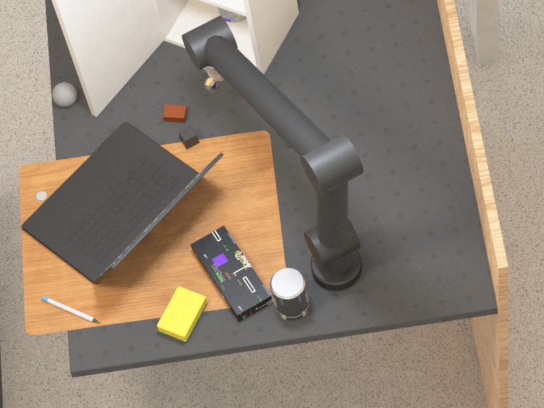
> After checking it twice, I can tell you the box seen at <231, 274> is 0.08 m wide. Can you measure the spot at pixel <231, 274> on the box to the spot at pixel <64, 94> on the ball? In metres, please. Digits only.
0.56
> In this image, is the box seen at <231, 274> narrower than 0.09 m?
yes
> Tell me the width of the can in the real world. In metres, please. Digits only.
0.06
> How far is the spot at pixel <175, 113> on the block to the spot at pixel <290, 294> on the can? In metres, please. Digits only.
0.54
